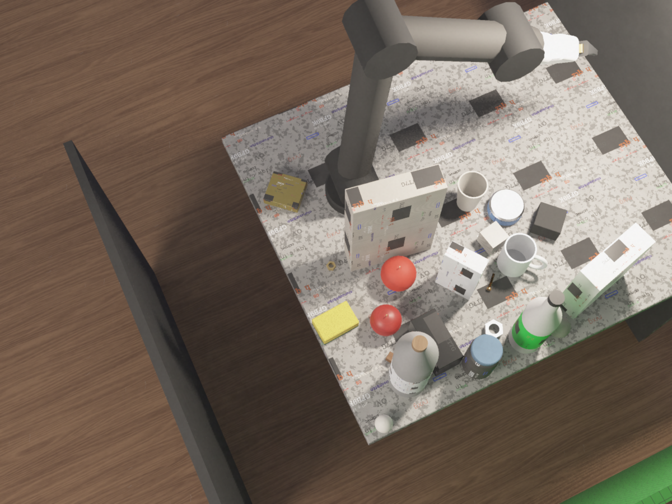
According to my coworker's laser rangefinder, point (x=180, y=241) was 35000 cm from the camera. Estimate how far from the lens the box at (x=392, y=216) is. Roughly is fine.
172 cm
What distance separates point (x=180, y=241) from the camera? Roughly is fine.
I think there's been a mix-up: it looks like 270 cm, not 35000 cm.
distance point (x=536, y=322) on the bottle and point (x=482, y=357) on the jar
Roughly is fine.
14 cm
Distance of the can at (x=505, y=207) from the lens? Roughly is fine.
199 cm
